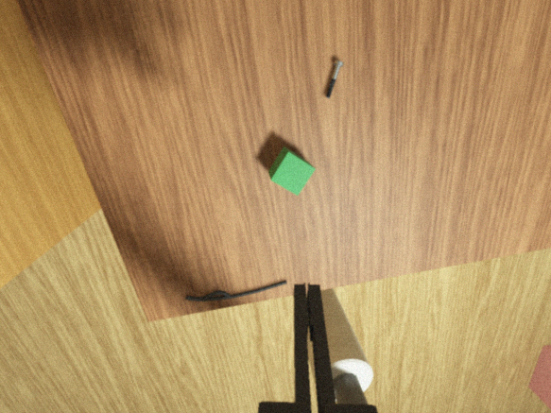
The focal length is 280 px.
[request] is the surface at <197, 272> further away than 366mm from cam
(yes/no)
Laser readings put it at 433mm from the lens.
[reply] Yes.
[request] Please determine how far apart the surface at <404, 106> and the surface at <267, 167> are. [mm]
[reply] 203mm.
